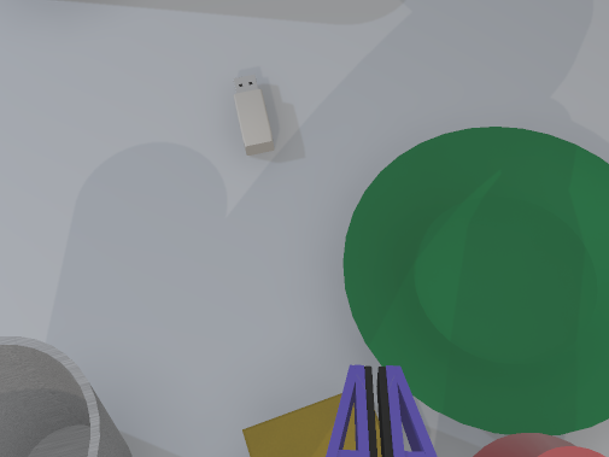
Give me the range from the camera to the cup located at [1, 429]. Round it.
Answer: ~28 cm
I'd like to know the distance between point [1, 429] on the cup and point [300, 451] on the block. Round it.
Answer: ~12 cm
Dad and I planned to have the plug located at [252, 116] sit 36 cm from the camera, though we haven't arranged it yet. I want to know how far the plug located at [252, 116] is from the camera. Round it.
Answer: ~37 cm
